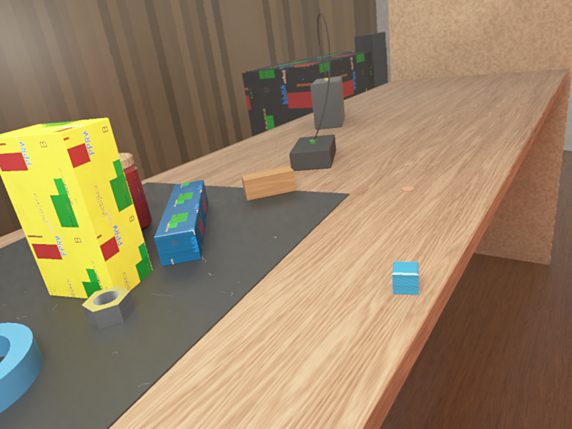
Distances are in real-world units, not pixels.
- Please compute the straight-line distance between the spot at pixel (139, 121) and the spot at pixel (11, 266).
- That's roughly 310.5 cm.
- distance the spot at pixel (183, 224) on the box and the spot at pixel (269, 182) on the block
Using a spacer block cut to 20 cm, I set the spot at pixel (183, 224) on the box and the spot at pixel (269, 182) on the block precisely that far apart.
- No need to estimate: it's 20 cm.
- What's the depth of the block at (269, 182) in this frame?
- The camera is 66.7 cm from the block at (269, 182).
